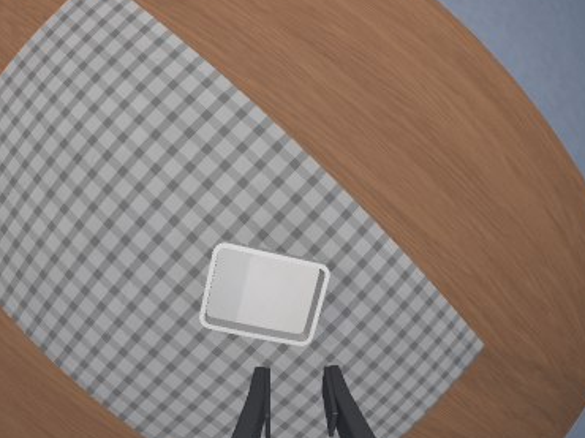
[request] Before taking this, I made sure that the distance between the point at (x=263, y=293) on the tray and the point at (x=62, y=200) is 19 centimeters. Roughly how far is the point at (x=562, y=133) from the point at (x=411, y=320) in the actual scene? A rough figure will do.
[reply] 184 centimeters
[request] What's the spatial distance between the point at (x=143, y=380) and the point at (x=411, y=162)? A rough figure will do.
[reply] 31 centimeters
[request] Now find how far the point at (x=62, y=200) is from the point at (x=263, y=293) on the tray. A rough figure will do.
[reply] 19 centimeters
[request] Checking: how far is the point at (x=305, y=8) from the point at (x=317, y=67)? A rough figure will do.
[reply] 6 centimeters
